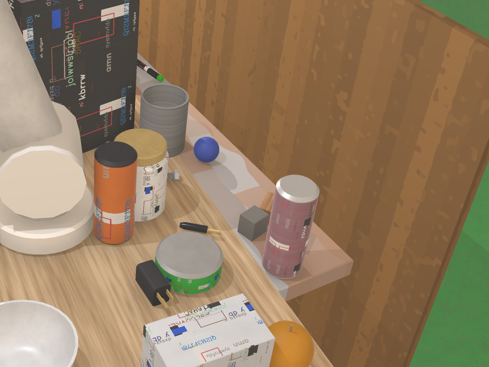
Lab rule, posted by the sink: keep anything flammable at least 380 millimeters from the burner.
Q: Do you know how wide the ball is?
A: 38 millimeters
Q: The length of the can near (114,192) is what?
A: 138 millimeters
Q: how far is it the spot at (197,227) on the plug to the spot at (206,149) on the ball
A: 156 millimeters
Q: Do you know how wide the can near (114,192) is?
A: 51 millimeters
